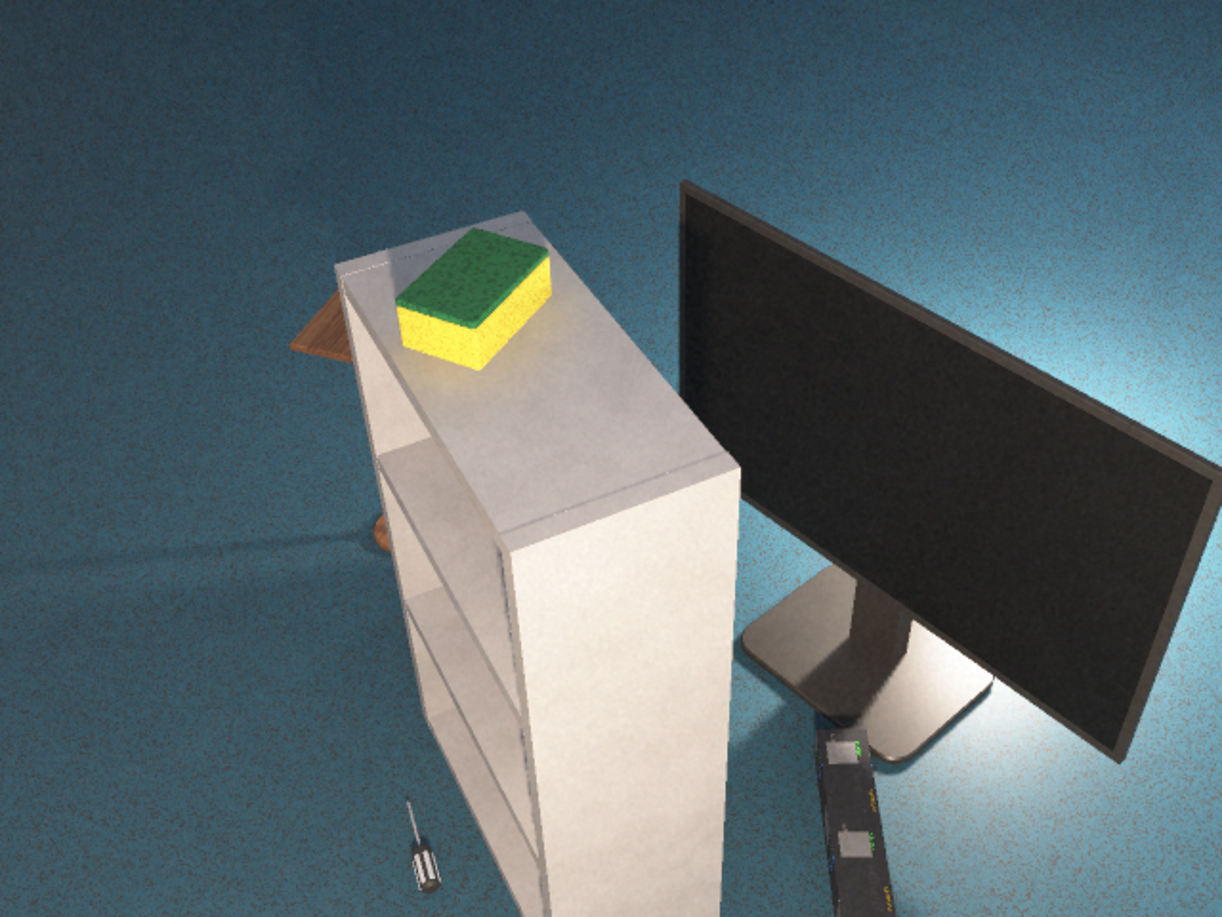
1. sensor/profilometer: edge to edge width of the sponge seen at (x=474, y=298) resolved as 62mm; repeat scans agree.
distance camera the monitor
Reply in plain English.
The camera sees the monitor at a depth of 1027mm.
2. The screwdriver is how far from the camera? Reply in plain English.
The camera is separated from the screwdriver by 1054mm.
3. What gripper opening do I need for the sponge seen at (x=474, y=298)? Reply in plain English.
The span of the sponge seen at (x=474, y=298) from edge to edge is 62mm.
